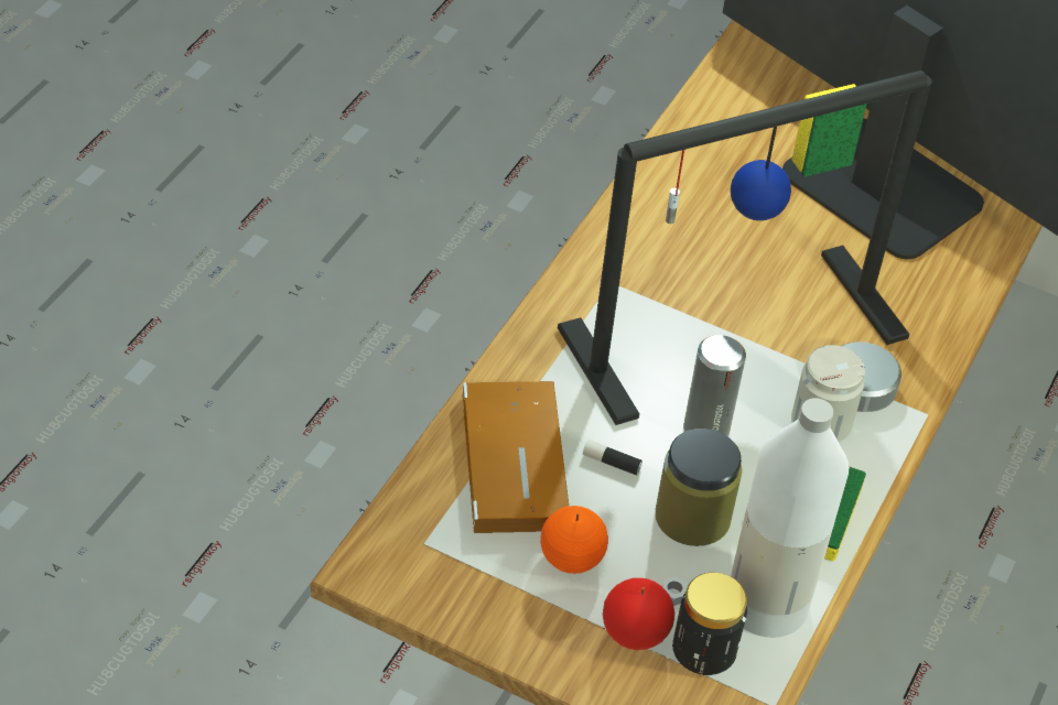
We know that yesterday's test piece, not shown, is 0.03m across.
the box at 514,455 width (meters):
0.1
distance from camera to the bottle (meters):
2.01
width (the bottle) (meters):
0.09
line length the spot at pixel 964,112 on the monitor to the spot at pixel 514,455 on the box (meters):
0.69
